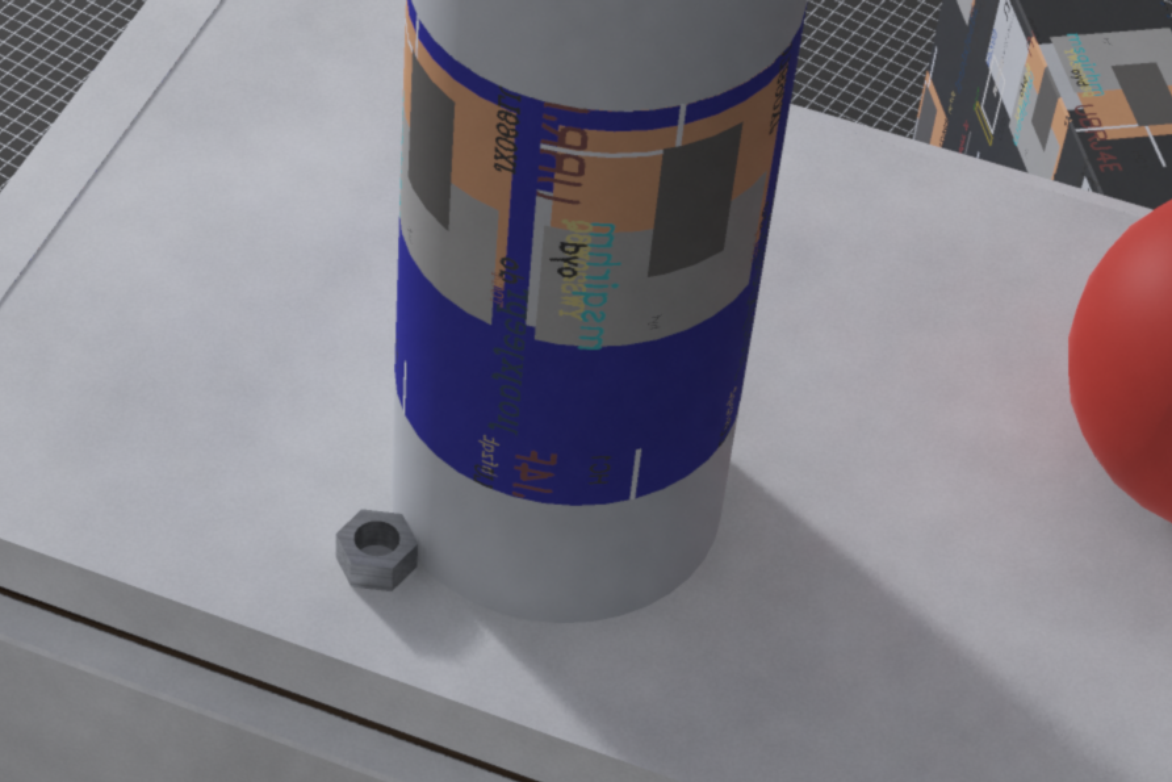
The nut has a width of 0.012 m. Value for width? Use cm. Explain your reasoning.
True span = 1.2 cm (from the question)
There's nothing to calculate: the width is 1.2 cm.
